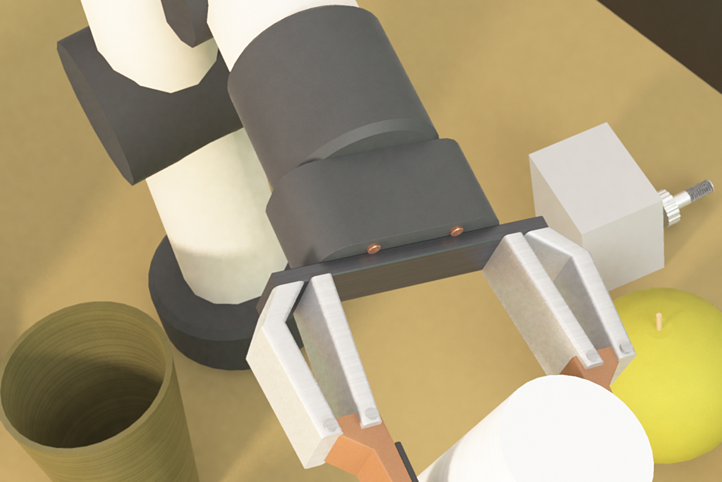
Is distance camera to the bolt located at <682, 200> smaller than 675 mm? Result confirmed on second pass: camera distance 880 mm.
No.
